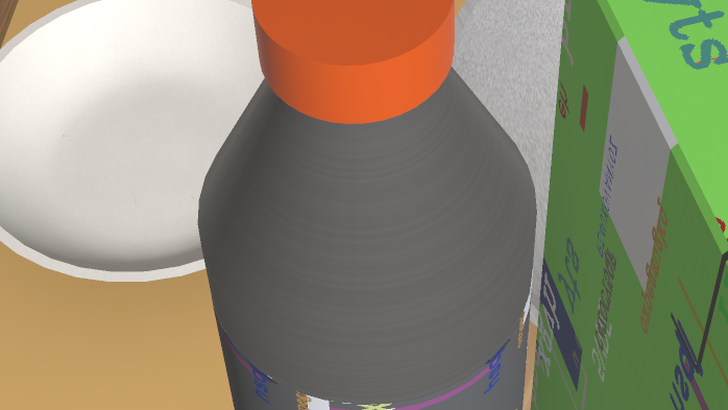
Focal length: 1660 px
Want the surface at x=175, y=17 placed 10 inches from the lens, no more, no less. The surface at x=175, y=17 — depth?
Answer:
Roughly 18.5 inches.
